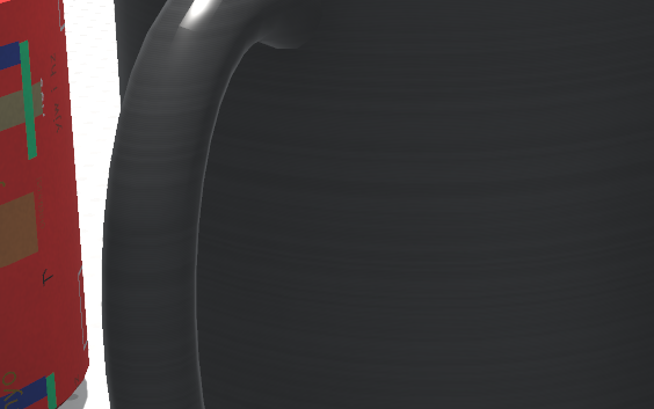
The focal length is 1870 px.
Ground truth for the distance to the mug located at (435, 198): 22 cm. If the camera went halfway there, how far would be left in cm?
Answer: 11 cm
